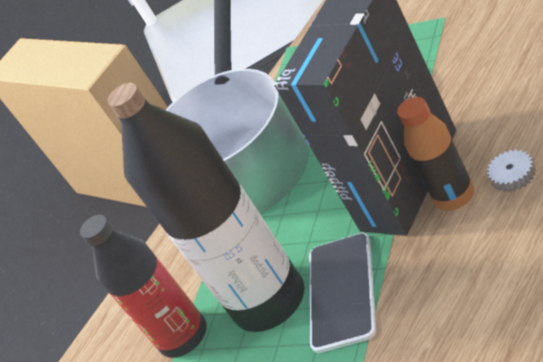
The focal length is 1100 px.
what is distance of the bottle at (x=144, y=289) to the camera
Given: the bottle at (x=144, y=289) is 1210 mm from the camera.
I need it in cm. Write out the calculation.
Distance = 121.0 cm (given)
There's nothing to calculate: the depth is 121.0 cm.
